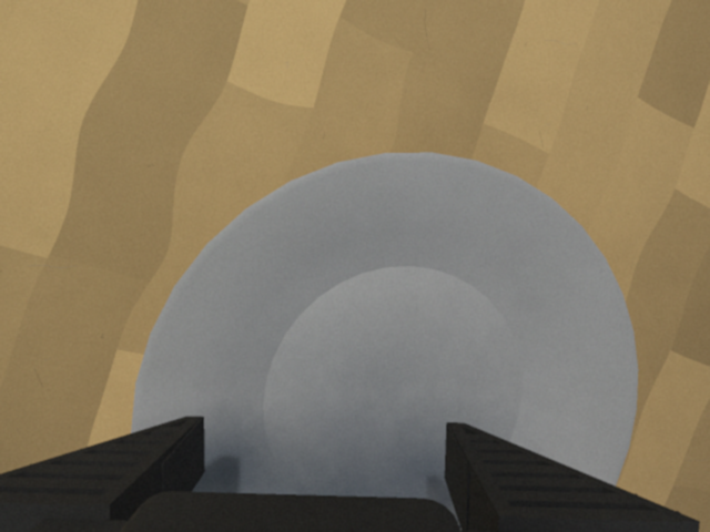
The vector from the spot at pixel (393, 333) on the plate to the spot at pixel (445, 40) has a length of 12.5 cm.
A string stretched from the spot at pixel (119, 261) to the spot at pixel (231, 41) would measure 9.4 cm.
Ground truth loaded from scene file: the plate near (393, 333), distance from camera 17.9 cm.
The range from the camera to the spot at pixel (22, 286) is 15.3 cm.
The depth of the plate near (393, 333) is 17.9 cm.
